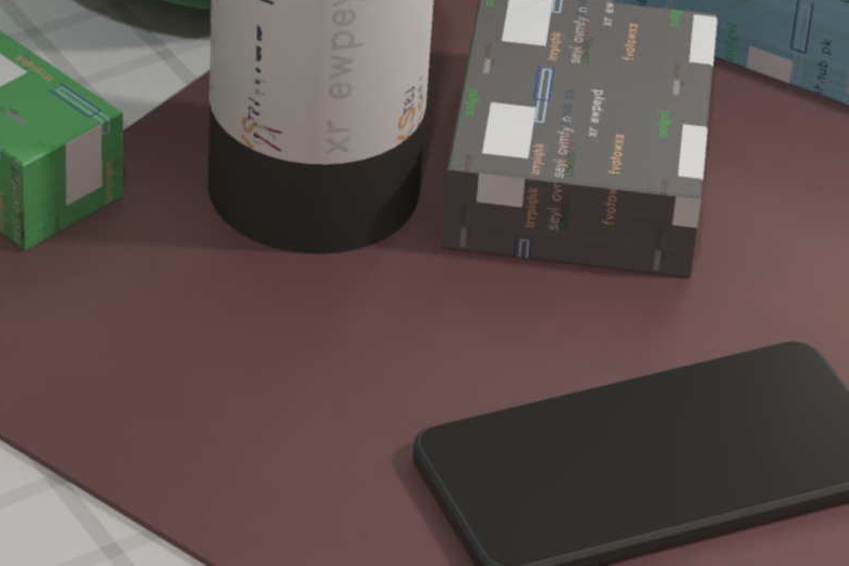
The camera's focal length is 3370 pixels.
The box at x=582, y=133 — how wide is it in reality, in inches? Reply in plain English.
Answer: 3.4in, roughly.
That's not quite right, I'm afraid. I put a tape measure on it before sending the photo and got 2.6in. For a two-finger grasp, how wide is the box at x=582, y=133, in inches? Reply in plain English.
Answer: 2.6in wide.
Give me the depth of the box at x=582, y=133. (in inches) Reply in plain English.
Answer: Depth: 35.5in.
